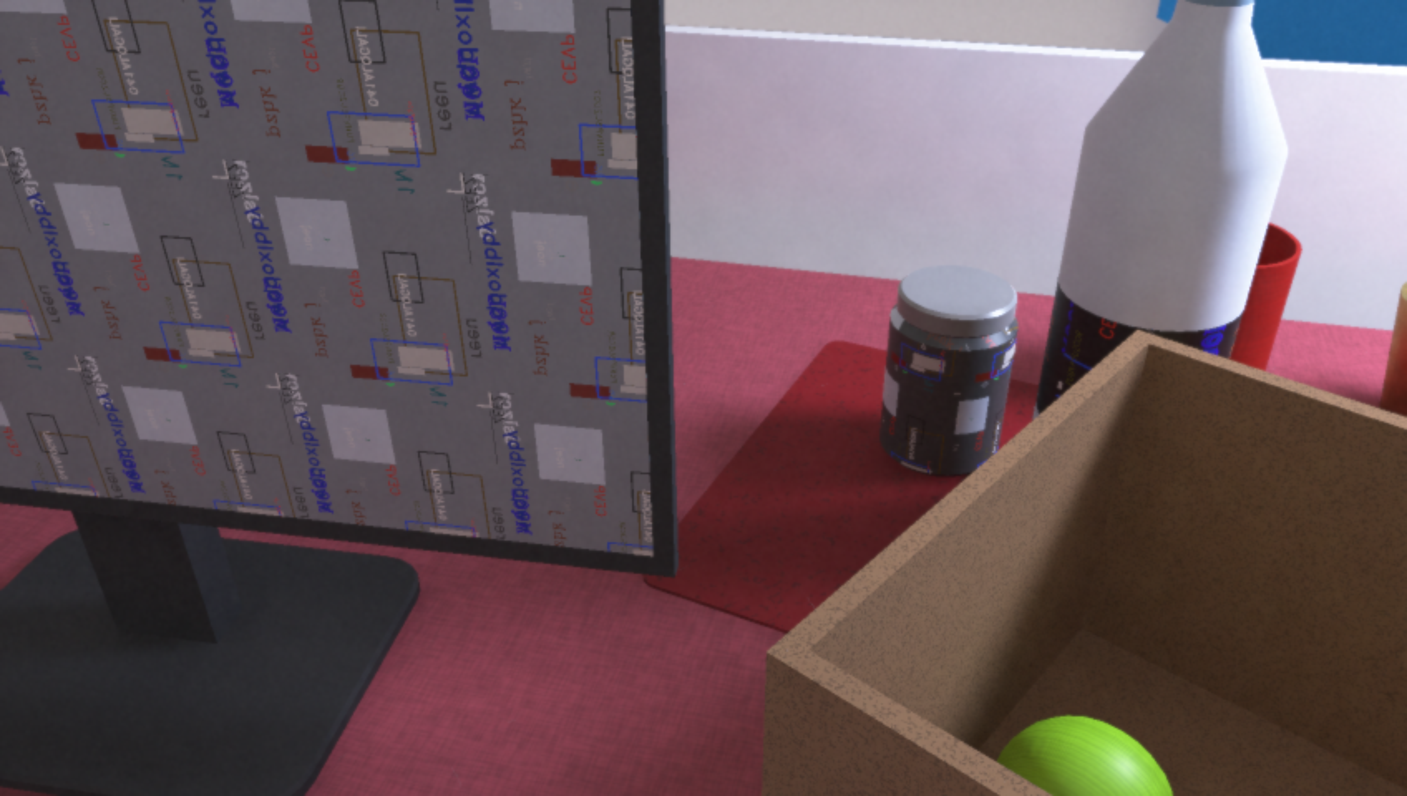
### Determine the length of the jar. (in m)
0.128

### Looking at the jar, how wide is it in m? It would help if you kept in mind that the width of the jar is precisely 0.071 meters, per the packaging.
0.071

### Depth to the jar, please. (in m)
0.641

